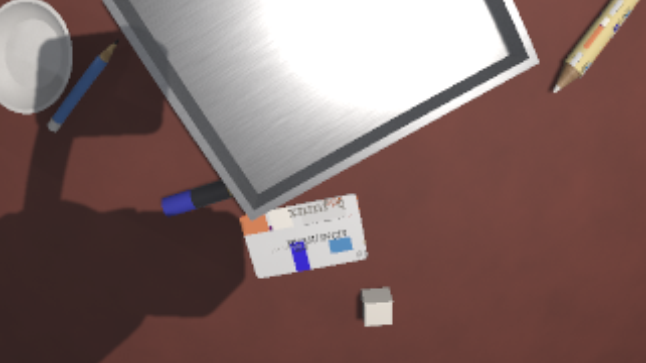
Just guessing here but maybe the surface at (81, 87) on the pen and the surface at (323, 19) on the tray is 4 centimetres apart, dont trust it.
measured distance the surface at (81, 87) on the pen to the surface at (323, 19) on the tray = 17 centimetres.
